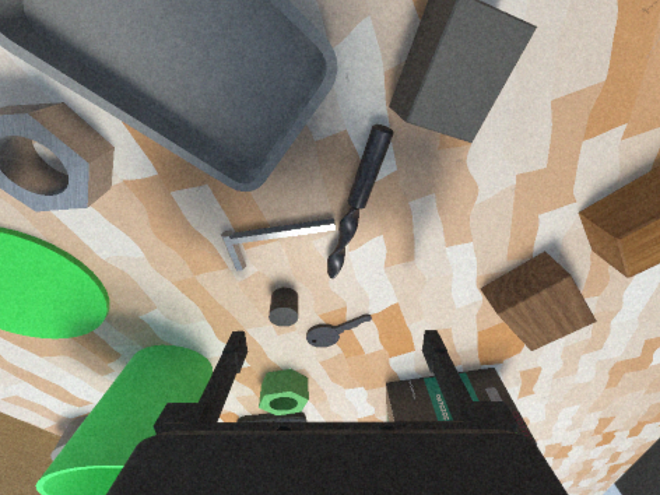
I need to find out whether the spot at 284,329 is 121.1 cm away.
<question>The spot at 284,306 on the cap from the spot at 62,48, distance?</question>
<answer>About 14.9 cm.</answer>
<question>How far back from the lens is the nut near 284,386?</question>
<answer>About 24 cm.</answer>
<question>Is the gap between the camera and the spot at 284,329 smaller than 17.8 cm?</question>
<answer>No.</answer>
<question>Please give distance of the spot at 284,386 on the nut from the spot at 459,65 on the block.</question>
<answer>About 24.1 cm.</answer>
